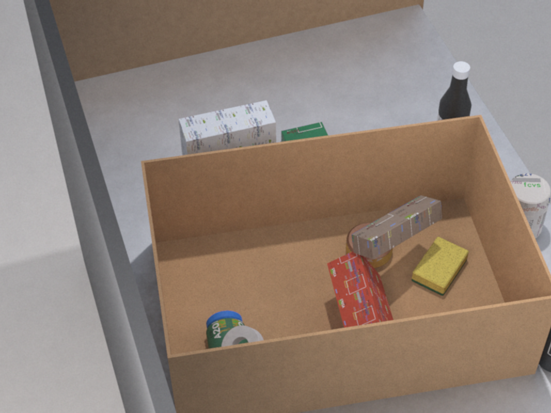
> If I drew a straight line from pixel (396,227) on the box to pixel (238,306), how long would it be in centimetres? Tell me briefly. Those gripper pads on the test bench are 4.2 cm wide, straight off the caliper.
As the crow flies, pixel (396,227) on the box to pixel (238,306) is 31 cm.
